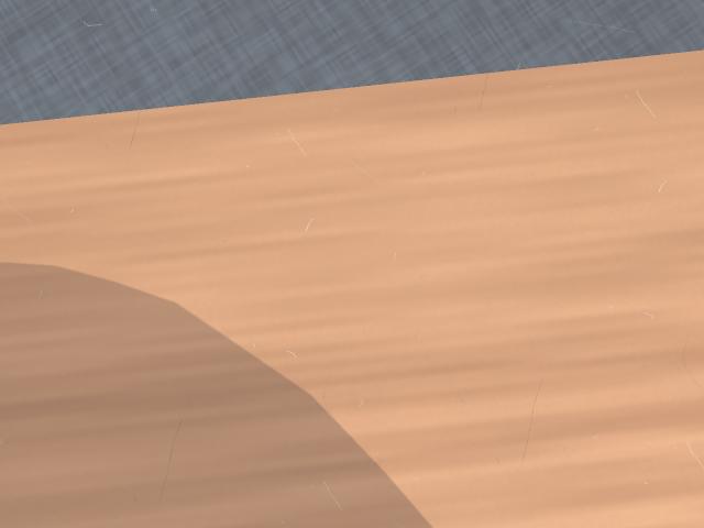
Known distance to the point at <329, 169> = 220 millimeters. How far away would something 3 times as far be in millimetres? 660
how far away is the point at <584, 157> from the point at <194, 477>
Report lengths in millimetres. 76
